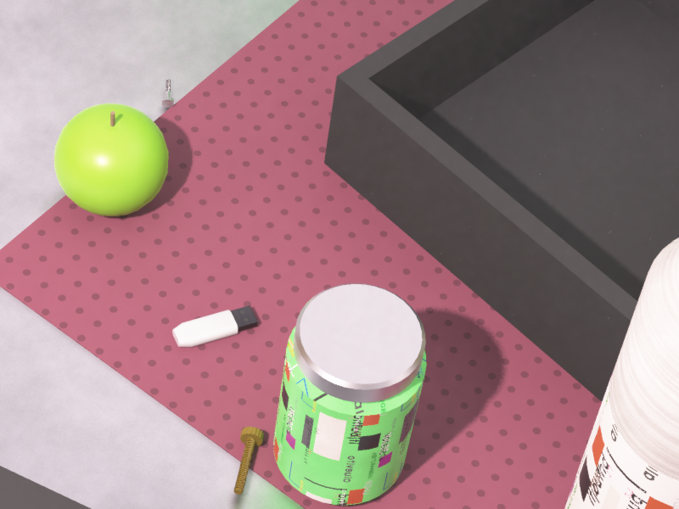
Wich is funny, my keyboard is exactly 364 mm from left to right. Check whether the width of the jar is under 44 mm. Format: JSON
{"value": false}

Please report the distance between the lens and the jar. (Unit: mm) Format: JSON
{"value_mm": 1025}

